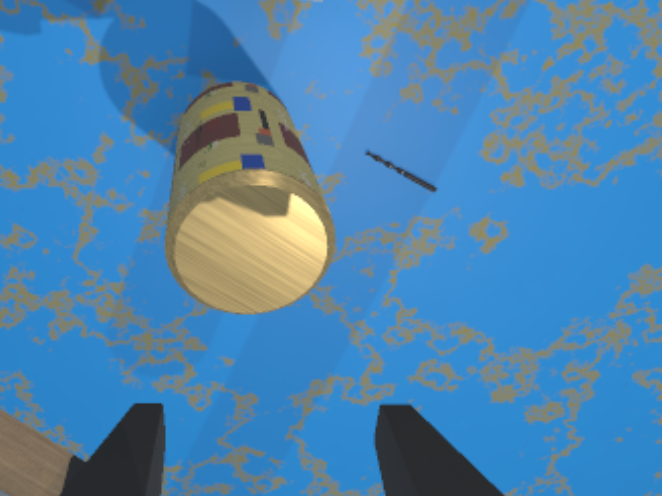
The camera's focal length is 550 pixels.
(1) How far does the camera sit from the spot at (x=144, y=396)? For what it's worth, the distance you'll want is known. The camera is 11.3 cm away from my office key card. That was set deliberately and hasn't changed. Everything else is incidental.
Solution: The camera sees the spot at (x=144, y=396) at a depth of 40.2 cm.
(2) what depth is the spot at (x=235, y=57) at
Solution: Seen from the camera, the spot at (x=235, y=57) lies at a depth of 28.1 cm.
